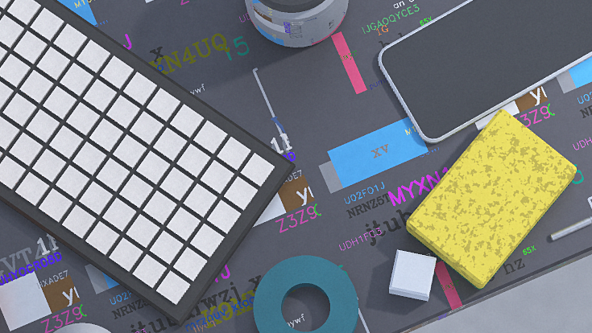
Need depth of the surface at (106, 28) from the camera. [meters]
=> About 1.92 m from the camera.
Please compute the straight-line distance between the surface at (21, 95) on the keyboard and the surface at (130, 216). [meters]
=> I get 0.11 m.
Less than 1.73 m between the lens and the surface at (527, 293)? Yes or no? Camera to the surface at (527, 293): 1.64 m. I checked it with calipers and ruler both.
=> Yes
